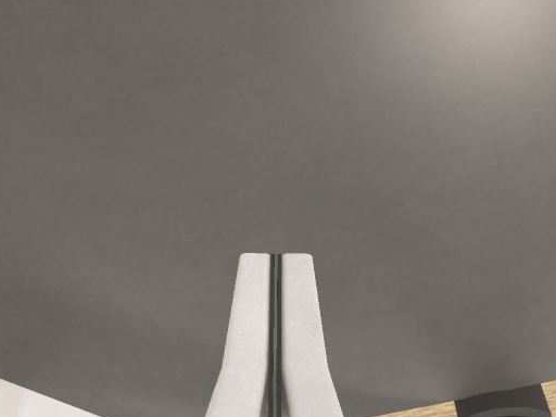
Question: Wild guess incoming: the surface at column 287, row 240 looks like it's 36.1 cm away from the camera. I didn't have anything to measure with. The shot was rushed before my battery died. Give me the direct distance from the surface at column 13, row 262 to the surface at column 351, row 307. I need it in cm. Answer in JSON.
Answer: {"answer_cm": 24.5}

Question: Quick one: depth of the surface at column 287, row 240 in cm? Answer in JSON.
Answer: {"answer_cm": 30.3}

